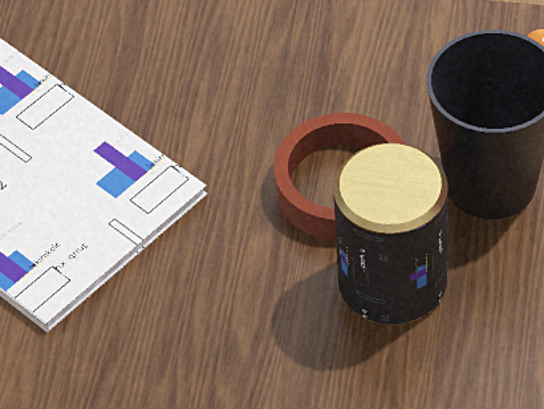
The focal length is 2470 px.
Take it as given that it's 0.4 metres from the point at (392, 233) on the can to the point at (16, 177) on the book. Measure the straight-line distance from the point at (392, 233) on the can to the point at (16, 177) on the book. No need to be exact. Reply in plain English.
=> I'll go with the given 0.4 metres.
